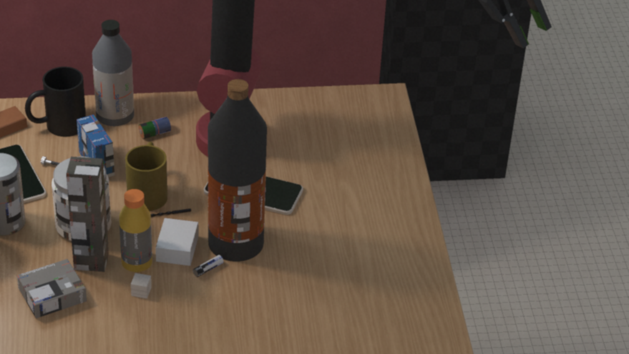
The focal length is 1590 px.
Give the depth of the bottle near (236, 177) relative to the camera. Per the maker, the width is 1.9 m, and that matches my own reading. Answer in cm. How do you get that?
1.9 m can't be right, so I'll go by the picture.
Physical span ≈ 8.6 cm
Edge pixels: (208, 170), (265, 170)
Span in pixels = 265 - 208 = 57 px
Depth = focal length * physical span / span in pixels = 1590 * 8.6 / 57 = 239.9 cm
